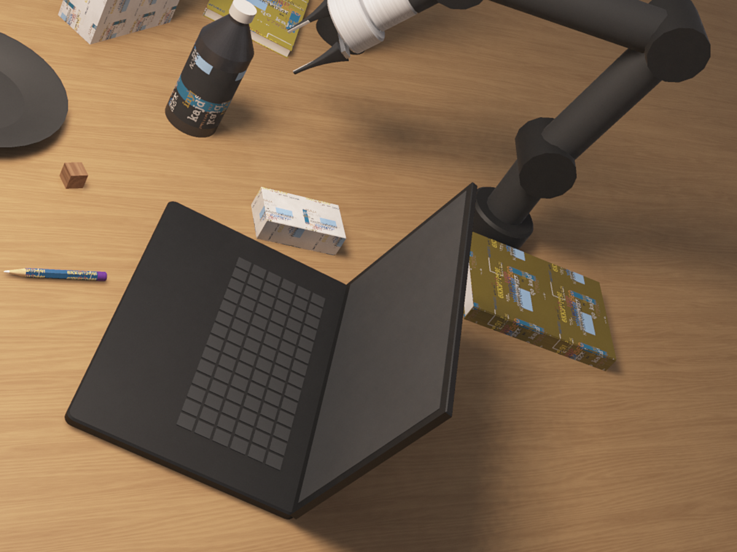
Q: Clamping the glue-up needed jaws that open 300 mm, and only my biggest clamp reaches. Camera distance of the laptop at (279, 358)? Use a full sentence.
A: The range from the camera to the laptop at (279, 358) is 1181 mm.
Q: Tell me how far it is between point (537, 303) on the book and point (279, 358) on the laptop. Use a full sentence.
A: The direct distance between point (537, 303) on the book and point (279, 358) on the laptop works out to 423 mm.
